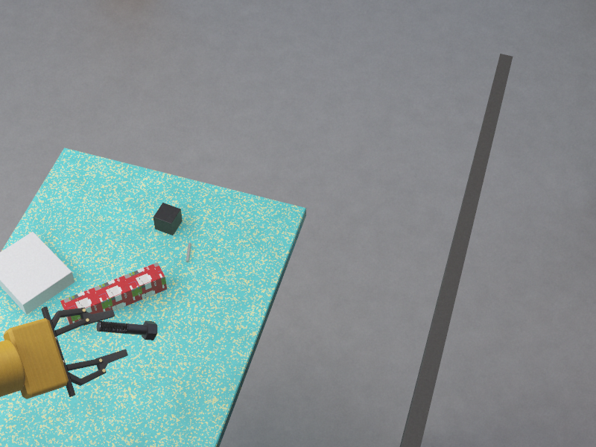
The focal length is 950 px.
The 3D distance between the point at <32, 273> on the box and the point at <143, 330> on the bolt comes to 0.4 m.
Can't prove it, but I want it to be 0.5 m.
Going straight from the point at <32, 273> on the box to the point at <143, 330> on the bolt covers 0.4 m.
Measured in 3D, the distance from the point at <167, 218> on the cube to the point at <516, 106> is 1.9 m.
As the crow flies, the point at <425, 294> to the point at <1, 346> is 1.8 m.
